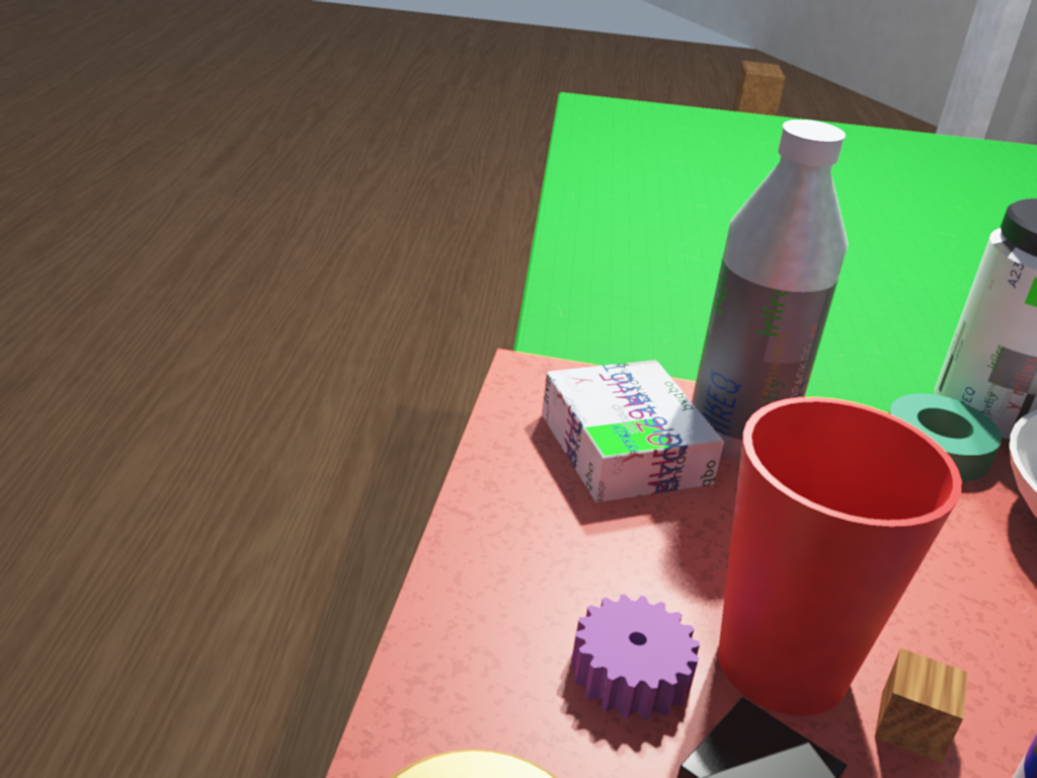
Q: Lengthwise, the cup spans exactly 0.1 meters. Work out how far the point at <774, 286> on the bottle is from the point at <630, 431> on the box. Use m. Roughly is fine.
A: I get 0.08 meters.
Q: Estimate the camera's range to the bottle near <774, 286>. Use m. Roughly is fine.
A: The camera is 0.4 meters from the bottle near <774, 286>.
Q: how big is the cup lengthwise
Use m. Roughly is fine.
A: From what you told me, 0.1 meters.
